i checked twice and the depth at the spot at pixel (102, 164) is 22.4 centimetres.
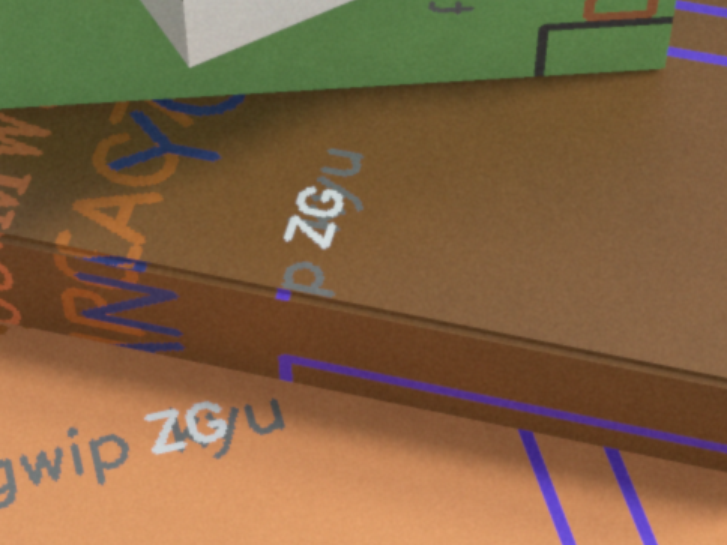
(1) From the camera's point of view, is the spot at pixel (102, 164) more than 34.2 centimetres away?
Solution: No
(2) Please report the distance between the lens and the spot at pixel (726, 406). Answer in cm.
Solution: ~20.9 centimetres
